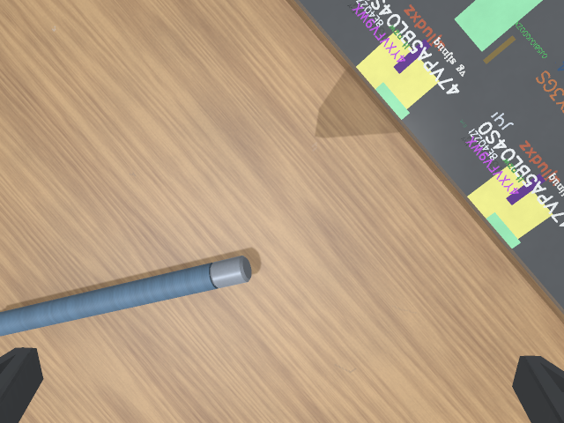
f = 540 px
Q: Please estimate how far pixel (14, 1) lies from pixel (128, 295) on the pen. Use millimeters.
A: 120
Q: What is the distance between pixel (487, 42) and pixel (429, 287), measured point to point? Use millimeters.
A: 819
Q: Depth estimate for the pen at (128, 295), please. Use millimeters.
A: 211
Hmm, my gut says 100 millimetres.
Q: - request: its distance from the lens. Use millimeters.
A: 211
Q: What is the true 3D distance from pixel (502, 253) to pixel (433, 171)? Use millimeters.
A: 37
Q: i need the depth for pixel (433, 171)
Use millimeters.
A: 185
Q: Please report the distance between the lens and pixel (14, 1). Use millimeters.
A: 205
